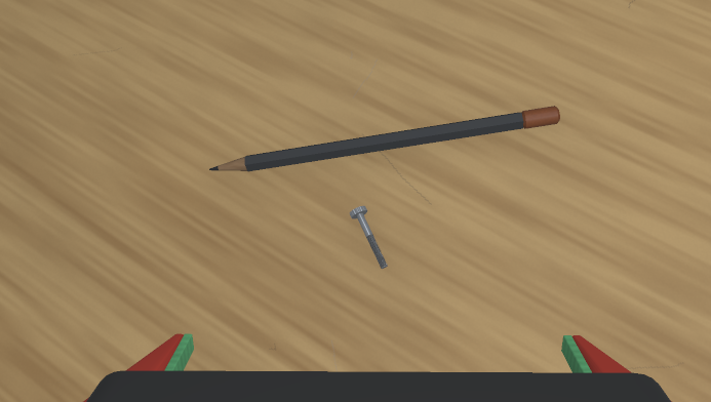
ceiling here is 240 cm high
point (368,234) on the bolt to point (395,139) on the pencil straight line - 4.1 cm
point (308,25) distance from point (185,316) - 14.1 cm
